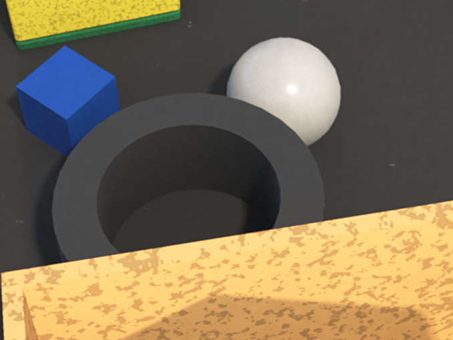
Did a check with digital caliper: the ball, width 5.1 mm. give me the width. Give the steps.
5.1 mm can't be right, so I'll go by the picture.
Depth ≈ 52.2 cm
Edges: (243, 54), (336, 112)
Apparent span = √((336 − 243)² + (112 − 54)²) = 110 px
Focal length ≈ 1140 px
Actual span = depth × apparent span / focal length = 52.2 × 110 / 1140 = 5.0 cm
